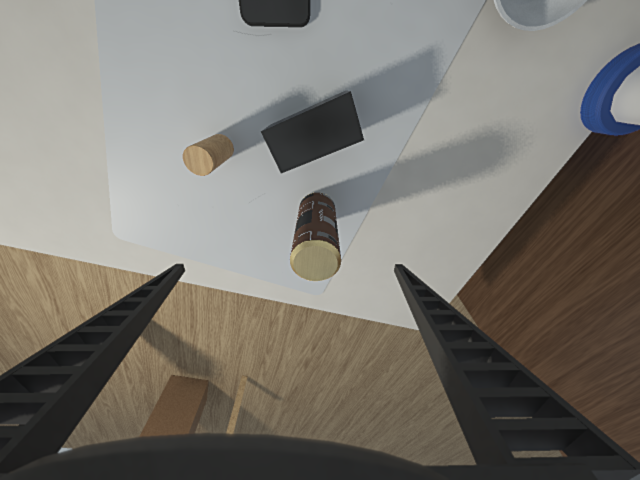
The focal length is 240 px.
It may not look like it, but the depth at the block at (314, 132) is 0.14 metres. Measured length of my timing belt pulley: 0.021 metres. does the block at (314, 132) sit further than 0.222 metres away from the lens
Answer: no
